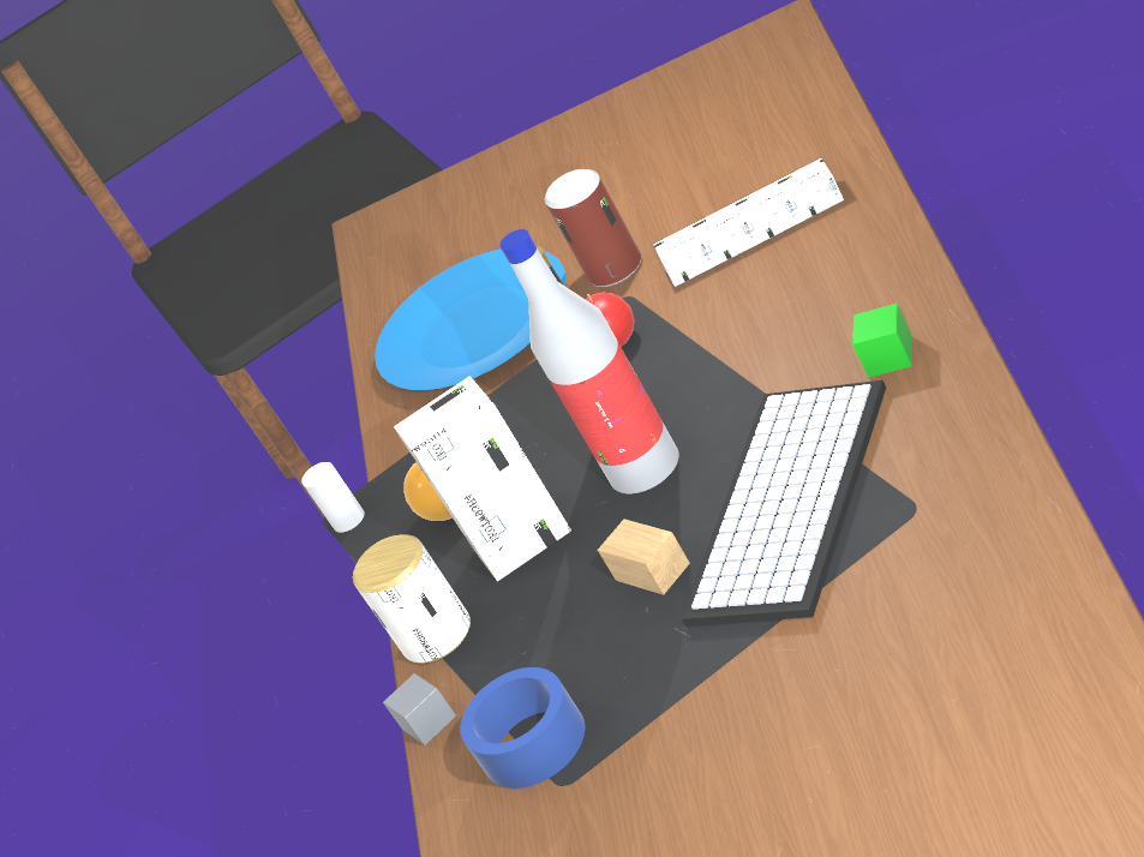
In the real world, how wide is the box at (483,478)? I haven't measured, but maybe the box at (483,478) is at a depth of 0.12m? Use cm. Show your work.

Depth ~ 234.2 cm
Opposite edges: (445, 503), (523, 452)
Apparent span = sqrt((523 - 445)**2 + (503 - 452)**2) = 93 px
Focal length ~ 2440 px
True span = depth * apparent span / focal length = 234.2 * 93 / 2440 = 8.9 cm
